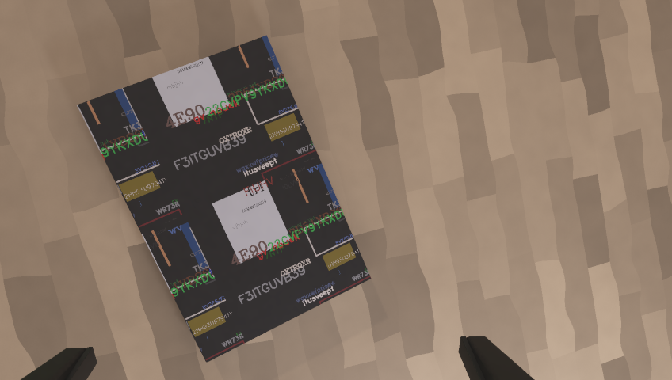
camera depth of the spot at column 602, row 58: 441 mm
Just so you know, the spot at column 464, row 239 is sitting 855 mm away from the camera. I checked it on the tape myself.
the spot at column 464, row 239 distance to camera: 855 mm
